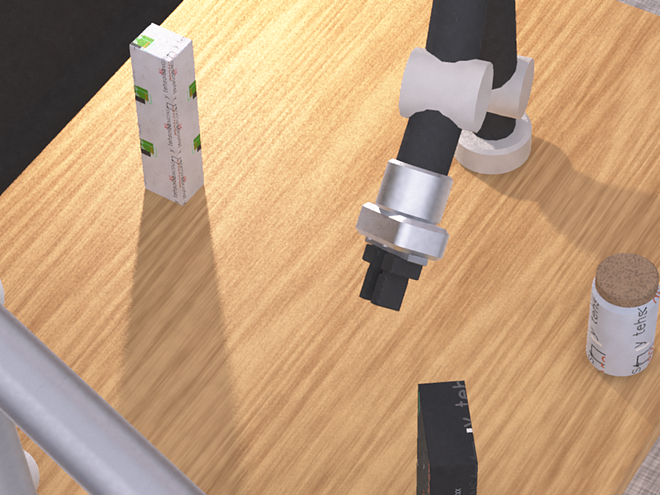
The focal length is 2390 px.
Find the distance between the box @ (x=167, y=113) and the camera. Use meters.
2.29

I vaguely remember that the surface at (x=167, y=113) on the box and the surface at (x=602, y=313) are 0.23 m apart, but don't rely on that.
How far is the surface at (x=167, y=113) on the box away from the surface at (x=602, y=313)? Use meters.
0.46

